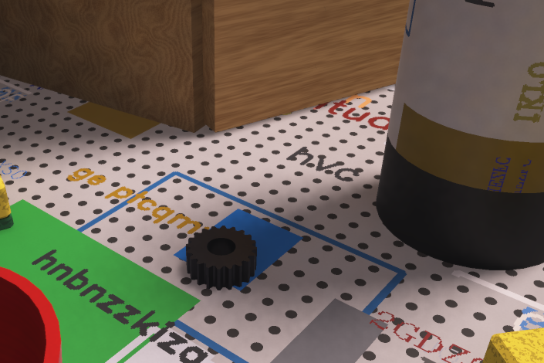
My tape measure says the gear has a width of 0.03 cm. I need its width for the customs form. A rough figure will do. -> 0.03 cm can't be right. It looks like about 0.03 metres.
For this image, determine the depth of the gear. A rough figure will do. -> 0.27 metres
